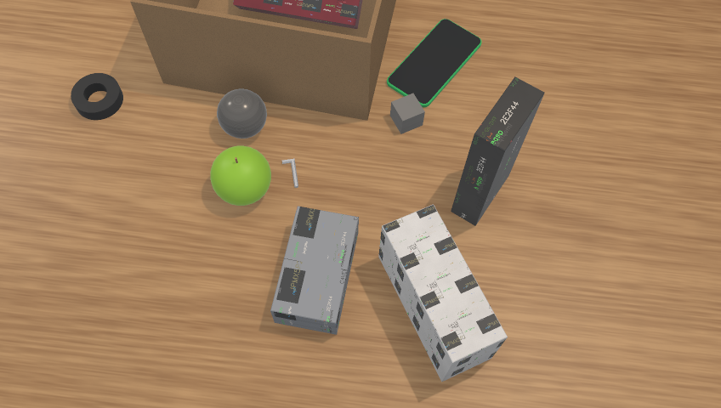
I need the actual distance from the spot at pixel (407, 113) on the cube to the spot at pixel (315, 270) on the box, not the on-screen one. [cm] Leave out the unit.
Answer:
26.2
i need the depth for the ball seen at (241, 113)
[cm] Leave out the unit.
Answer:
92.1
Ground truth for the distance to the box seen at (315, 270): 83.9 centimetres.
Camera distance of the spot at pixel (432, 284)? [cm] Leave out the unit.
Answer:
78.3
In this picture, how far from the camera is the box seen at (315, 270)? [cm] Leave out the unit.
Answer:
83.9
